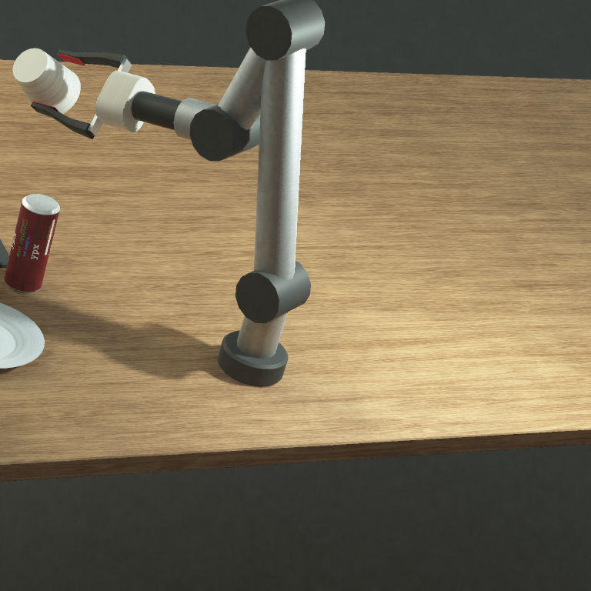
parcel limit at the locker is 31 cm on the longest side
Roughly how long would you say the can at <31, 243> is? 14 cm
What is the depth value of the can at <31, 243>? 298 cm
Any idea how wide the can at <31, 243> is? 5 cm
